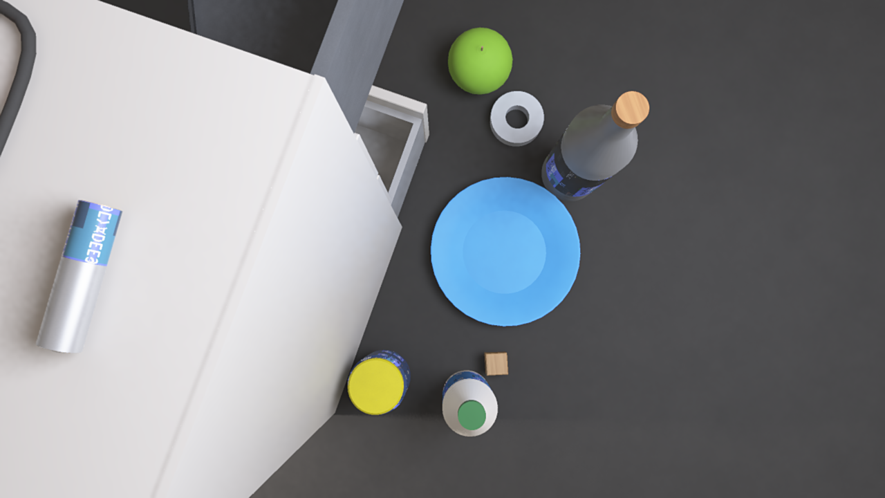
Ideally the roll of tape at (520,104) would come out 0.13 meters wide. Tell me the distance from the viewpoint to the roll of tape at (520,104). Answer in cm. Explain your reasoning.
Actual span ≈ 7.0 cm
Endpoints: (491, 110), (541, 127)
Span in pixels = √((541 − 491)² + (127 − 110)²) = 53 px
Focal length ≈ 670 px
Distance from the camera = focal length × actual span ÷ span in pixels = 670 × 7.0 ÷ 53 = 88.5 cm
